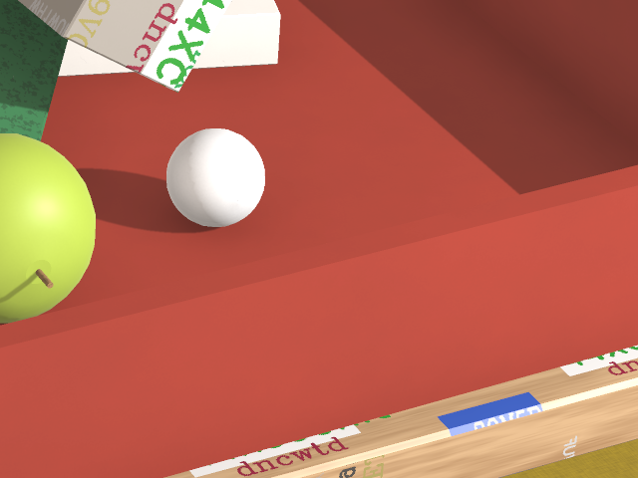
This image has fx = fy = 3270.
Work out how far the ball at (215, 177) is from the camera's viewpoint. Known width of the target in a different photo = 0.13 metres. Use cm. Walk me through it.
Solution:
Real span ≈ 3.9 cm
Endpoints: (166, 177), (264, 177)
Apparent span = 264 − 166 = 98 px
Depth = focal length × real span ÷ apparent span = 3270 × 3.9 ÷ 98 = 130.1 cm
